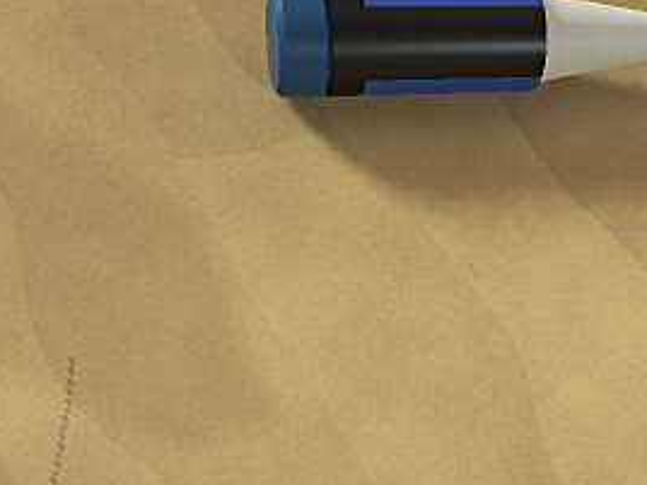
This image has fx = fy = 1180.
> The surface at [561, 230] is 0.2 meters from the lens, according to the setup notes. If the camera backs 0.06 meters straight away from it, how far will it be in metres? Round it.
It works out to 0.26 meters.
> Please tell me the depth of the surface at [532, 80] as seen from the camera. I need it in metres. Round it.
Depth: 0.2 meters.
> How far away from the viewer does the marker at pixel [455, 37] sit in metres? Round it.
0.2 meters.
